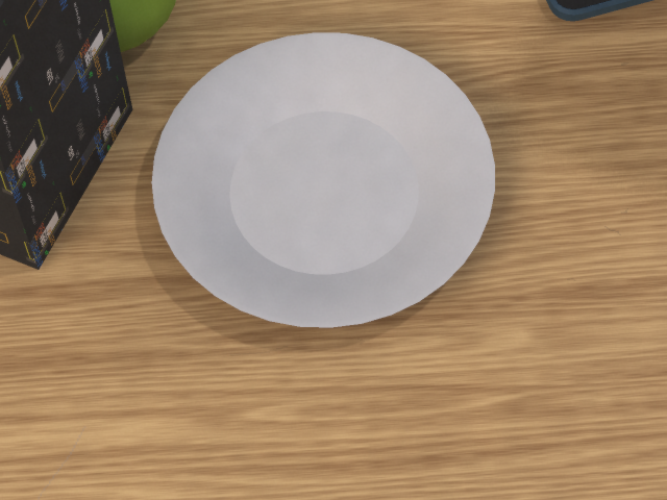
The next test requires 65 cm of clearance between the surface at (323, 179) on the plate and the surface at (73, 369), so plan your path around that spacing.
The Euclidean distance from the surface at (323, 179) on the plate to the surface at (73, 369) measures 14 cm.
